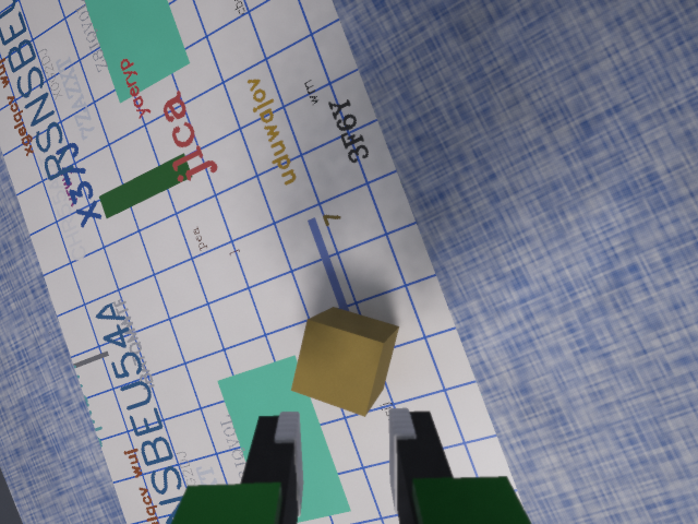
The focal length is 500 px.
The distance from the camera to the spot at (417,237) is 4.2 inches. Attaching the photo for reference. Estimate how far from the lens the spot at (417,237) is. 4.2 inches
